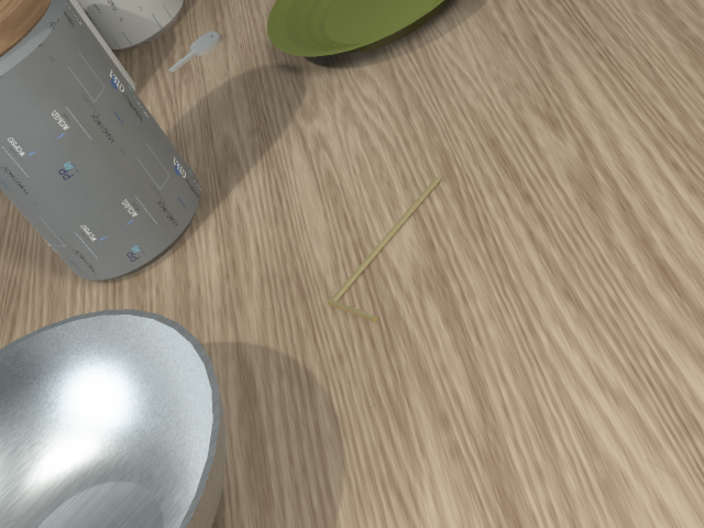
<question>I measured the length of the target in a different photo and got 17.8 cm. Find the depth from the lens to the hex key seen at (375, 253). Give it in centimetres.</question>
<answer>Its depth is about 49.9 cm.</answer>
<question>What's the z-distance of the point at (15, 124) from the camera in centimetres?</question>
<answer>50.9 cm.</answer>
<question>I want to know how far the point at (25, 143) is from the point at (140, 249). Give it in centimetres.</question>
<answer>About 8.2 cm.</answer>
